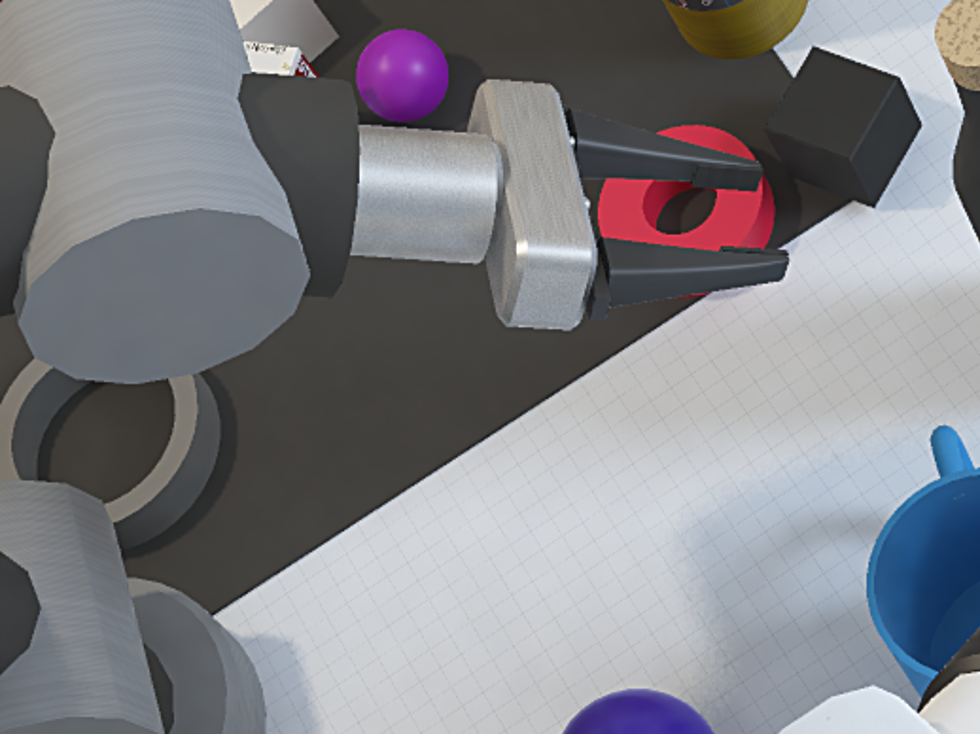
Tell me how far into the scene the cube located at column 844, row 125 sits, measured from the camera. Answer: 1.42 m
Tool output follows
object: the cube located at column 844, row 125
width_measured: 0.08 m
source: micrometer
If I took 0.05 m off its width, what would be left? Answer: 0.03 m
